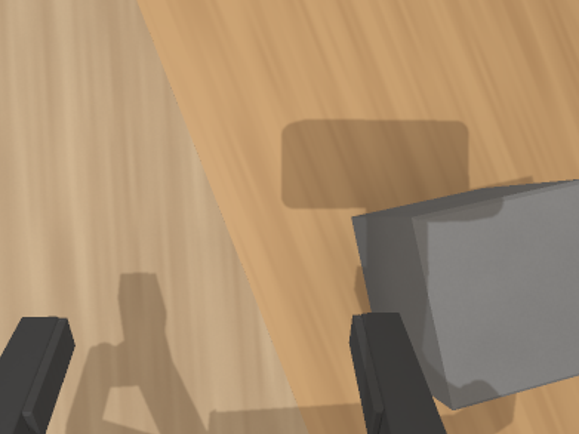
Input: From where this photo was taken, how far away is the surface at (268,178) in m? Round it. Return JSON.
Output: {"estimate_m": 0.18}
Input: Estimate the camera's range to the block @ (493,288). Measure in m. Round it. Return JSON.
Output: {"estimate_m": 0.15}
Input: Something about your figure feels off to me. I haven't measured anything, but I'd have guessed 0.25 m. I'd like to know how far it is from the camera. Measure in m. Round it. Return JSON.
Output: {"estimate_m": 0.15}
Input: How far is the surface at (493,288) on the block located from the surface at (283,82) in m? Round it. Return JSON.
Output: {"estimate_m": 0.1}
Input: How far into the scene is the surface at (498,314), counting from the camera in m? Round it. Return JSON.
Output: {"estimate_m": 0.15}
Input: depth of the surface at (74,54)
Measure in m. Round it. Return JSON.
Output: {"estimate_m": 0.17}
